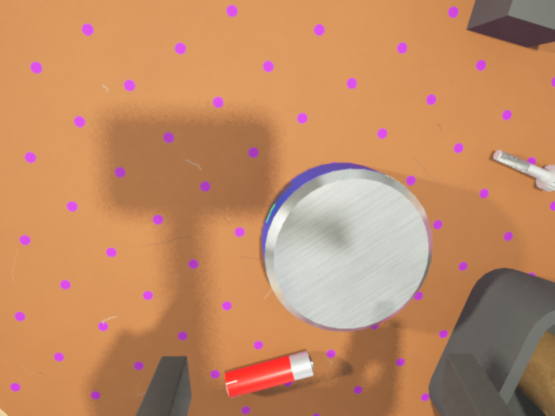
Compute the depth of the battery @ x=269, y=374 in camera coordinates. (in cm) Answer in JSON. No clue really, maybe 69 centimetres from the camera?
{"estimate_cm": 24.5}

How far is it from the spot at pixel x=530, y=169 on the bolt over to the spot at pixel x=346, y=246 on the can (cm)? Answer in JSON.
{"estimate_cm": 11.5}

